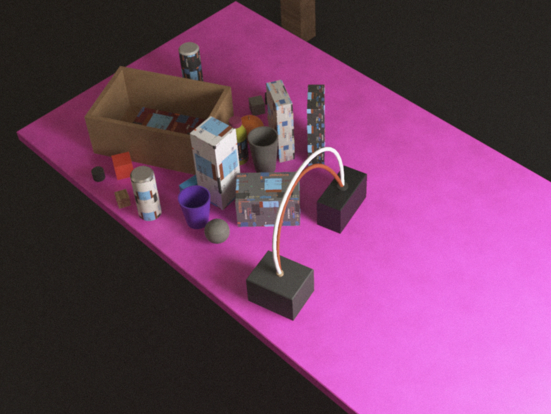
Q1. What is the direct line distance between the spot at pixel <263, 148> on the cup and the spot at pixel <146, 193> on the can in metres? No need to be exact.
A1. 0.3 m

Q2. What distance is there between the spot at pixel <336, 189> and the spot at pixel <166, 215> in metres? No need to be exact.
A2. 0.4 m

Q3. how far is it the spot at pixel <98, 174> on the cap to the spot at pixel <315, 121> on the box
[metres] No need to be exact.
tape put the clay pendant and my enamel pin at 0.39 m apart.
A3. 0.5 m

